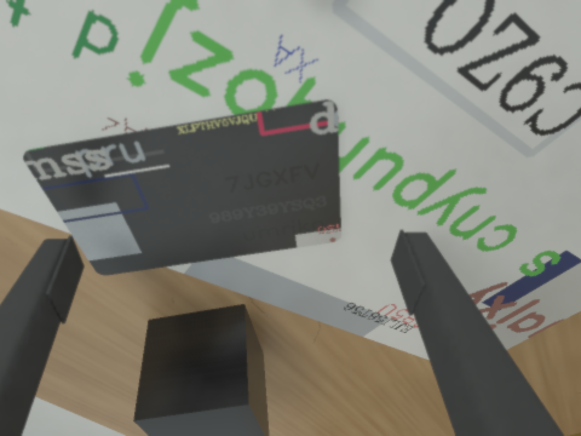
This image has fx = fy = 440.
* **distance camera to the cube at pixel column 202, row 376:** 15.2 centimetres
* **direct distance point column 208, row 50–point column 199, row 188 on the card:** 4.1 centimetres
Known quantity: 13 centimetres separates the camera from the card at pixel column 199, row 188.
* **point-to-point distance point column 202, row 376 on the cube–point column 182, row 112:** 9.5 centimetres
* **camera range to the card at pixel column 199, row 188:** 13 centimetres
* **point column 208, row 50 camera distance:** 10.3 centimetres
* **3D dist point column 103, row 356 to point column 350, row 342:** 11.3 centimetres
